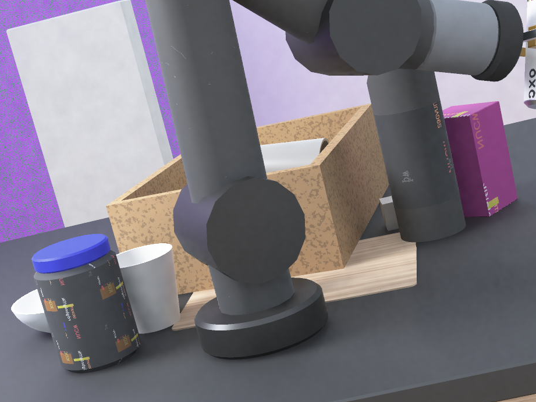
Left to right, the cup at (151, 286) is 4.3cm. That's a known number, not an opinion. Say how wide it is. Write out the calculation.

Physical size = 4.3 cm (given)
No estimate is needed, so the answer is 4.3 cm.
